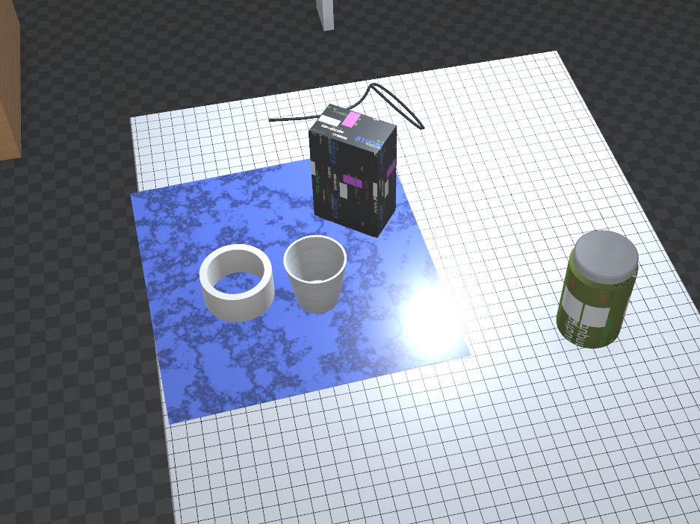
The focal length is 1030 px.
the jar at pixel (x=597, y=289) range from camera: 122.4 centimetres.
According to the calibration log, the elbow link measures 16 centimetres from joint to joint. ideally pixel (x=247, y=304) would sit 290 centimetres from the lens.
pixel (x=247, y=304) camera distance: 133.5 centimetres.
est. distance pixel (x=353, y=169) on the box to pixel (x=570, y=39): 202.1 centimetres.
